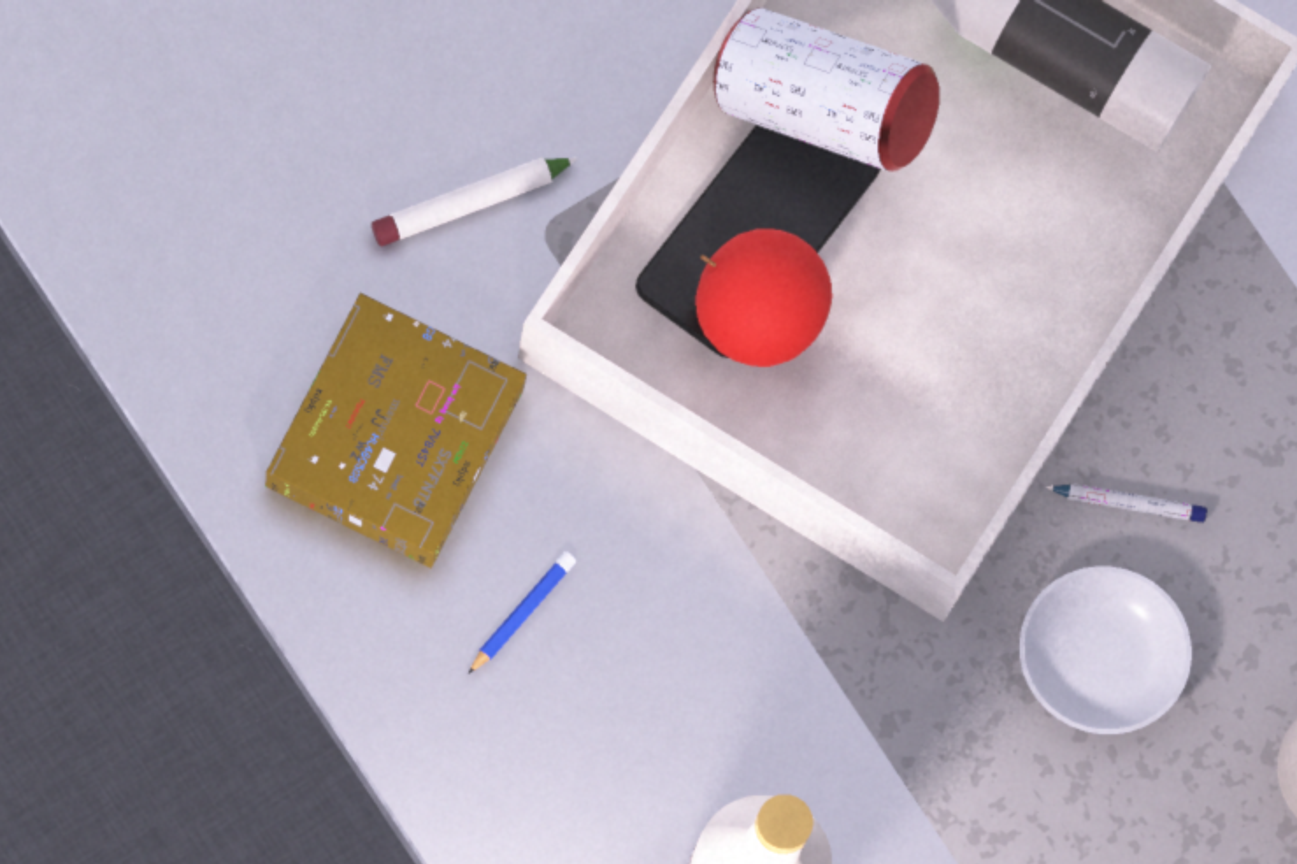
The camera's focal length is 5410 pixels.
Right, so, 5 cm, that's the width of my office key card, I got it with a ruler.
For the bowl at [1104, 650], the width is 10 cm.
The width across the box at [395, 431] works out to 11 cm.
